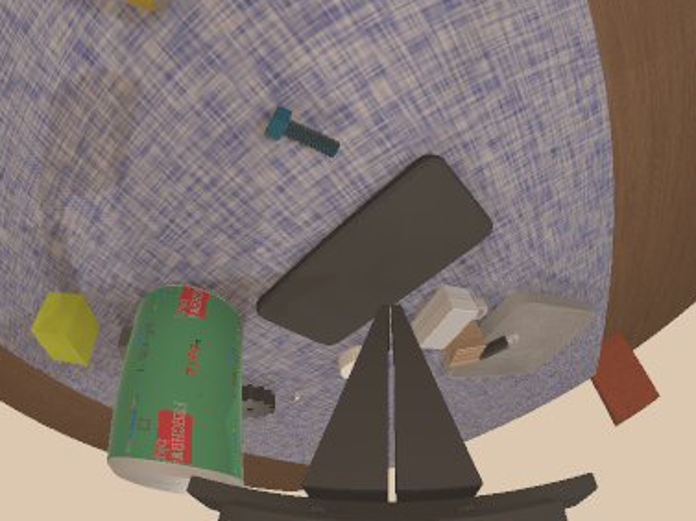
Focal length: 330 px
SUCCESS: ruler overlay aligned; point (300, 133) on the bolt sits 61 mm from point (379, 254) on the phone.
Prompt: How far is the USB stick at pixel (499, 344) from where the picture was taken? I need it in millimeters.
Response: 209 mm.

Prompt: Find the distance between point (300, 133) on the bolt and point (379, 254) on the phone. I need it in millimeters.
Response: 61 mm.

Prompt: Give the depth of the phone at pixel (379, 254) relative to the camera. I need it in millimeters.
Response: 136 mm.

